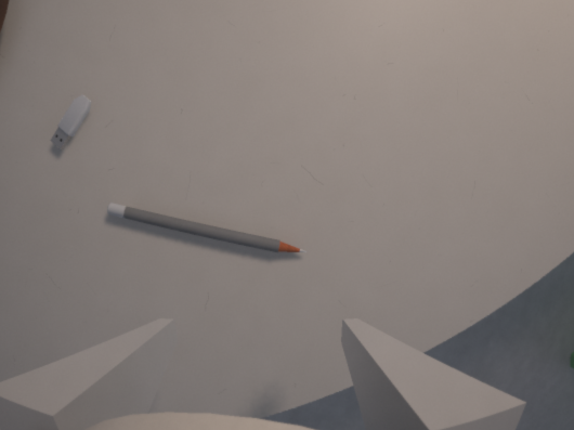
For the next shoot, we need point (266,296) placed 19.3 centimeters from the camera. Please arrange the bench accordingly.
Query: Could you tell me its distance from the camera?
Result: 20.1 centimeters
